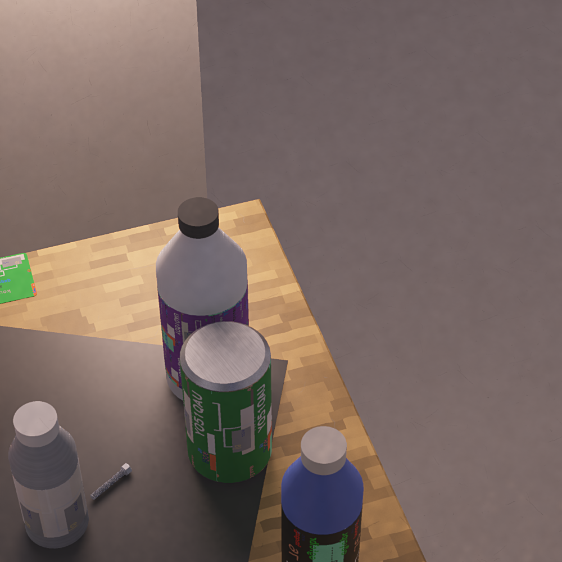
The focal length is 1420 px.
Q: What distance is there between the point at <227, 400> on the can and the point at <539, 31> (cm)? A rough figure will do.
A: ~213 centimeters
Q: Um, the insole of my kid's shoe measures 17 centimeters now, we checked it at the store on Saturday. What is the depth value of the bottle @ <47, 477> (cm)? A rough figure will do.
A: Somewhere near 99 centimeters.
